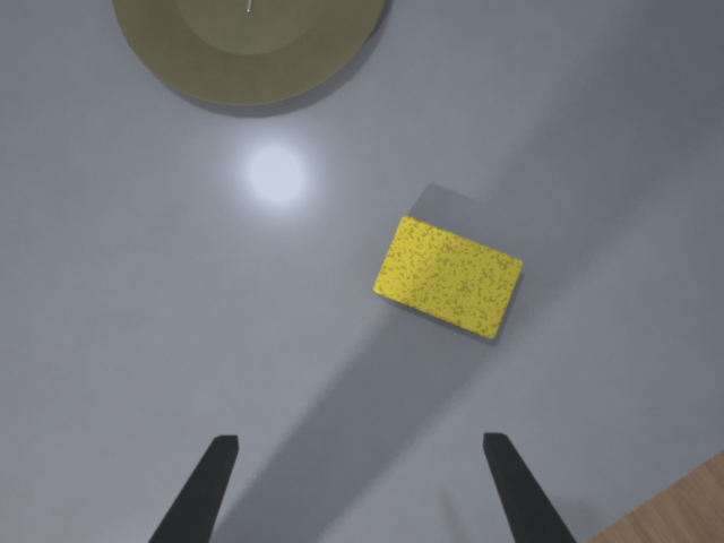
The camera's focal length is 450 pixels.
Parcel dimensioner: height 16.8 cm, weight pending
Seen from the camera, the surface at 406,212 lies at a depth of 41.5 cm.
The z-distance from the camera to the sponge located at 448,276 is 38.2 cm.
